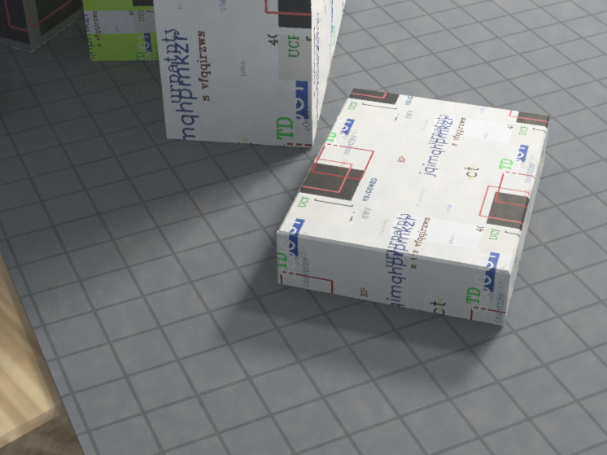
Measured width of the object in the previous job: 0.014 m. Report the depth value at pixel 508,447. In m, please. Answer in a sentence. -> The camera is separated from pixel 508,447 by 0.323 metres.
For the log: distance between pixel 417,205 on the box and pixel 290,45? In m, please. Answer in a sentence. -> Between pixel 417,205 on the box and pixel 290,45, the distance is 0.083 metres.
